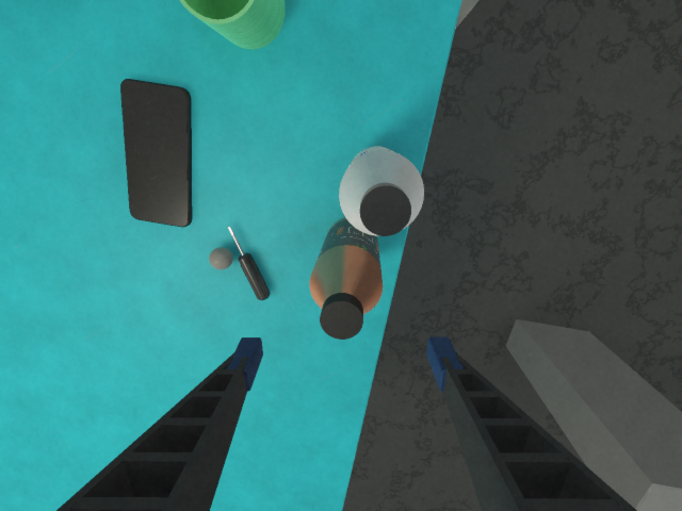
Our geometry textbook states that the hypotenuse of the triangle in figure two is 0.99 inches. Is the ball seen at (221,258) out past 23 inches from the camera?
No.

